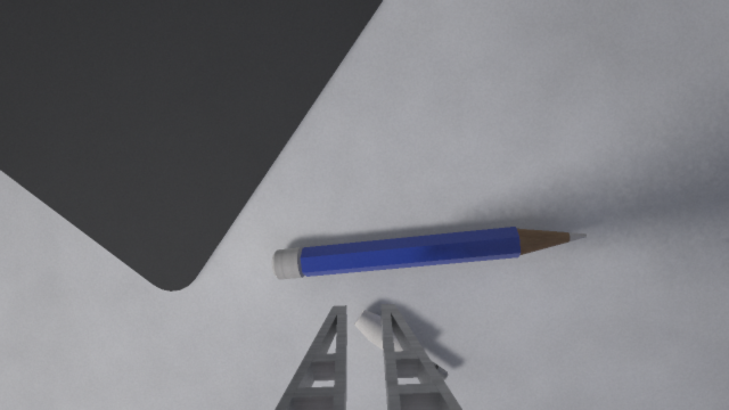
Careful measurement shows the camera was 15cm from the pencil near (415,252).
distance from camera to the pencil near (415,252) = 15cm
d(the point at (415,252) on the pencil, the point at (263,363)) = 7cm
